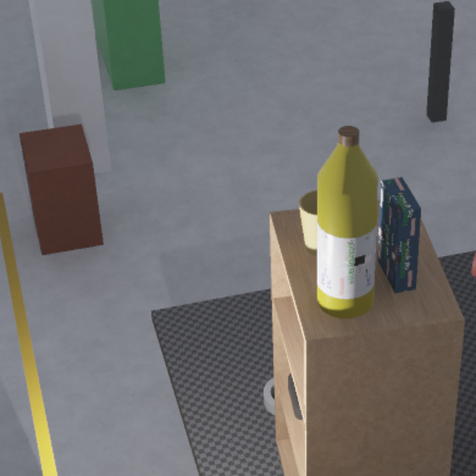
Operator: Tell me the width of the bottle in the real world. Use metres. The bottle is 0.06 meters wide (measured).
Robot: From what you told me, 0.06 meters.
